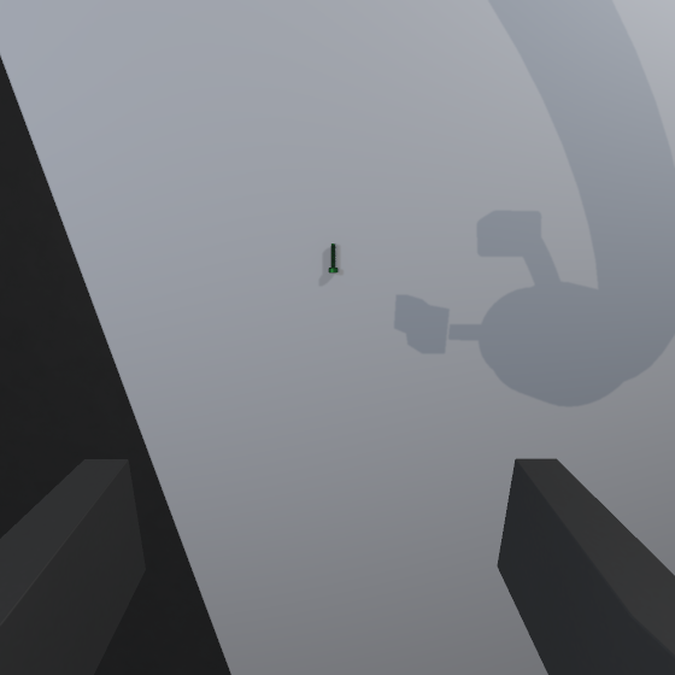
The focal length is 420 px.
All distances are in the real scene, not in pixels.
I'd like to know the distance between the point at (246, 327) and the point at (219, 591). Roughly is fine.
11 in
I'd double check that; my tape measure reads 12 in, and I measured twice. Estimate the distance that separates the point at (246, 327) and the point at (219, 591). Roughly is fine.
12 in
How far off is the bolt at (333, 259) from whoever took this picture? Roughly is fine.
14 in
